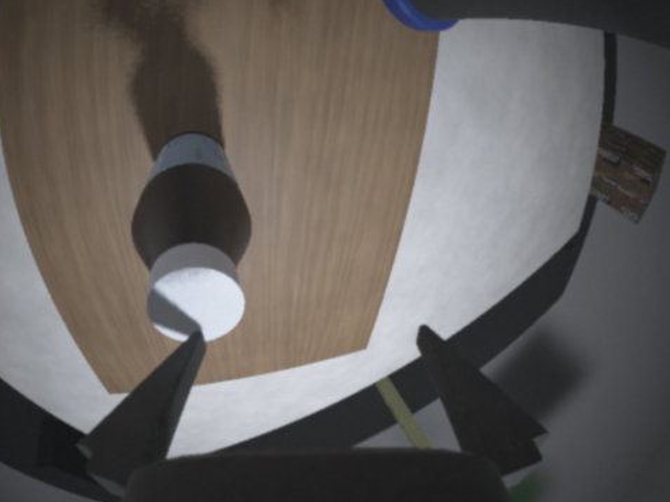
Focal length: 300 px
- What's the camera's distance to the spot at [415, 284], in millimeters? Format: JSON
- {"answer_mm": 392}
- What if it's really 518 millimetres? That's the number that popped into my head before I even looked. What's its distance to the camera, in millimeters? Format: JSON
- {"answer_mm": 392}
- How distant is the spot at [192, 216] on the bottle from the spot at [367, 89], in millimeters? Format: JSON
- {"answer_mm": 195}
